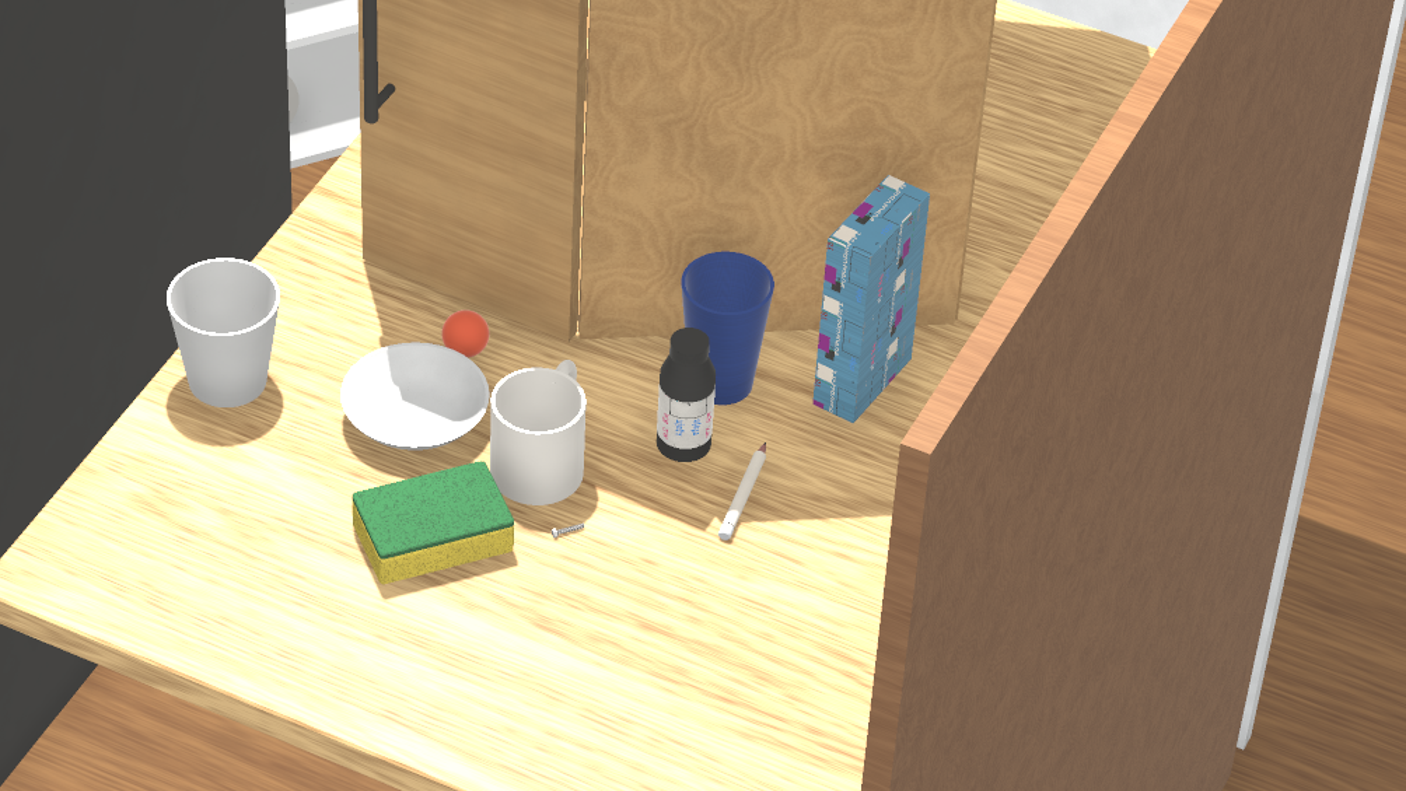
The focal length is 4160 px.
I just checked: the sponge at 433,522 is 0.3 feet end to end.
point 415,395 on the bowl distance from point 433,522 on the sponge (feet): 0.4
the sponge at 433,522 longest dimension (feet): 0.3
